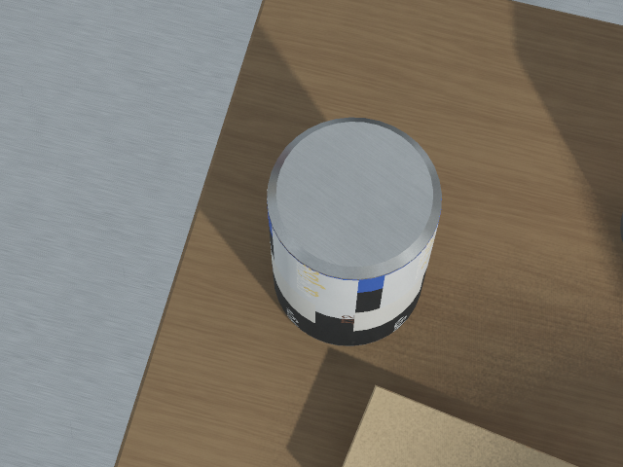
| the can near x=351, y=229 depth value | 543 mm. |
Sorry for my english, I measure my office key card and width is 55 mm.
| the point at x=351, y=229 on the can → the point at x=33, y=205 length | 1098 mm. |
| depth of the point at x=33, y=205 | 1582 mm. |
